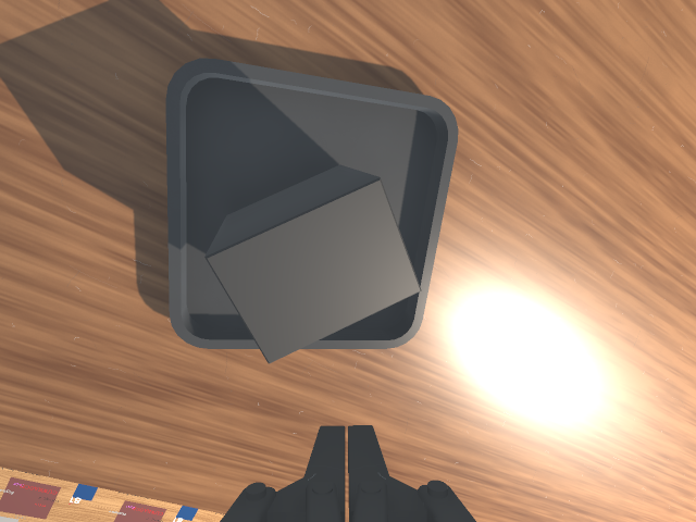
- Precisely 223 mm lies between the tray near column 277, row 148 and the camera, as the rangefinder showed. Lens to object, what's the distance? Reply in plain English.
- It's 223 mm away.
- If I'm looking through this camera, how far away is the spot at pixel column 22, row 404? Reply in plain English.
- The depth is 241 mm.
